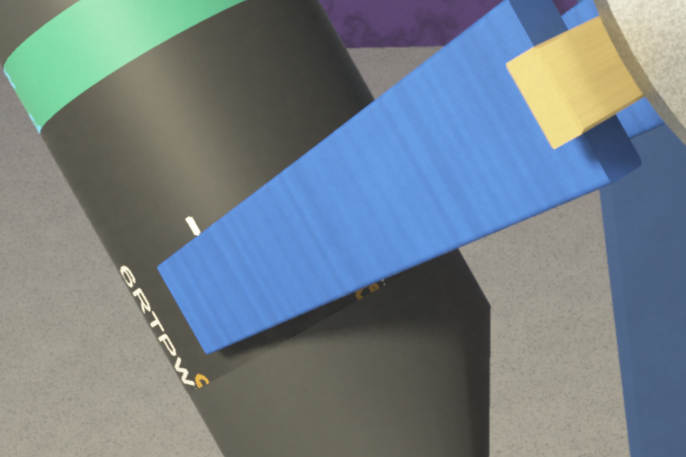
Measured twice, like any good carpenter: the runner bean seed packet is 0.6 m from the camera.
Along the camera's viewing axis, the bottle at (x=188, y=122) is 0.333 m out.
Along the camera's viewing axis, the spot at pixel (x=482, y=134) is 0.283 m out.
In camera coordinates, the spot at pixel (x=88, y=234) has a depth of 3.028 m.
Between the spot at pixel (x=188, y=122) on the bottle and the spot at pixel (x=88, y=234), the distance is 2.723 m.
